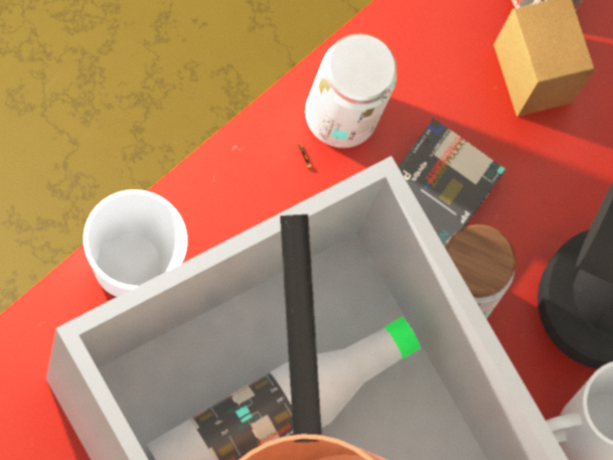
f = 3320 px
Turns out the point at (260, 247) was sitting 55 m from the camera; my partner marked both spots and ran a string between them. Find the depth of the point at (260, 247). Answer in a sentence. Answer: About 2.61 m, going by the photo. Is 55 m a typo?
